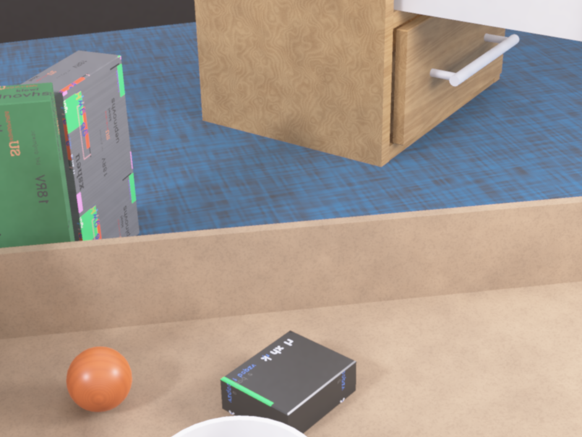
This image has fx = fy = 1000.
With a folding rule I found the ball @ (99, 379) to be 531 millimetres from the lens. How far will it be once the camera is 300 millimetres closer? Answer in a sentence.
That would be 231 millimetres.
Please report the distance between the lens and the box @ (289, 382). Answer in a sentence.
The camera is 536 millimetres from the box @ (289, 382).
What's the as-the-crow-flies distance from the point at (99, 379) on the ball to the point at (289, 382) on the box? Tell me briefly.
Straight line: 102 millimetres.
